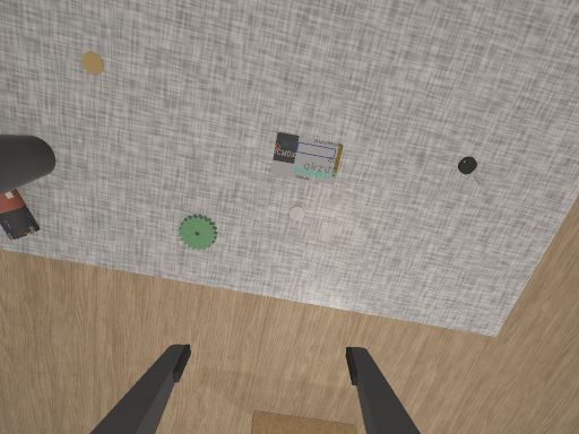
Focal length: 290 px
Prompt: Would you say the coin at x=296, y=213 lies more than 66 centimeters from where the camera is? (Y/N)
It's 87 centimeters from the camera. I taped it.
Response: Y.

